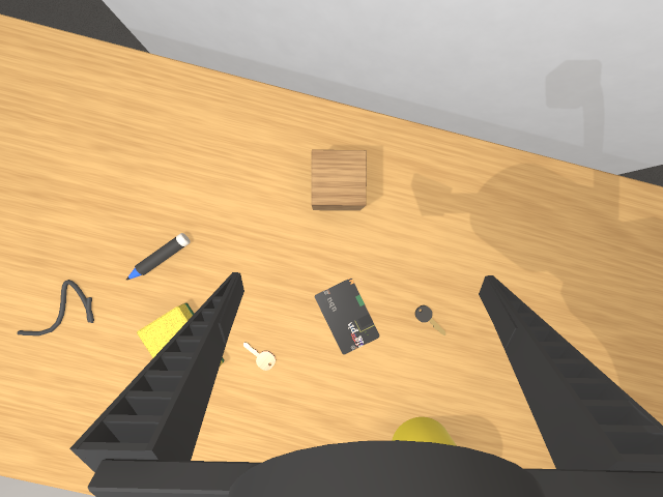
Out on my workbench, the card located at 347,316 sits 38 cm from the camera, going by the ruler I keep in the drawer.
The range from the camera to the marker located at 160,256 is 36 cm.
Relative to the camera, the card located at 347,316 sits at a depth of 38 cm.
